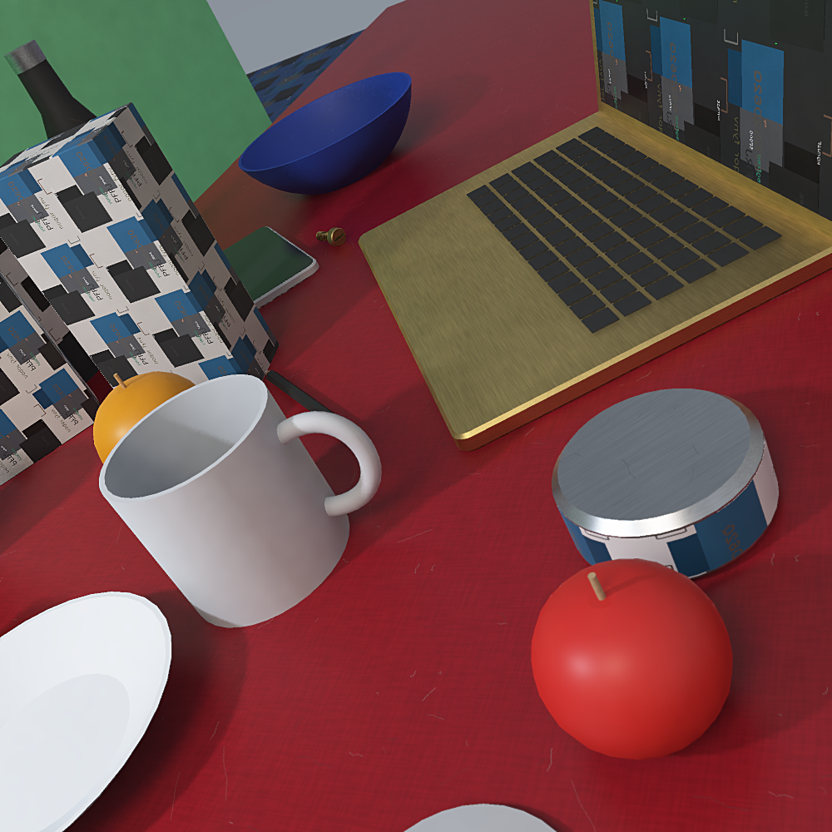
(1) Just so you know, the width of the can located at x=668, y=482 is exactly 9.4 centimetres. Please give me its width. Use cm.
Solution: 9.4 centimetres
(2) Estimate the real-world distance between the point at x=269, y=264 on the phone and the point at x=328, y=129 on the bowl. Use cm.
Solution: 29.7 centimetres
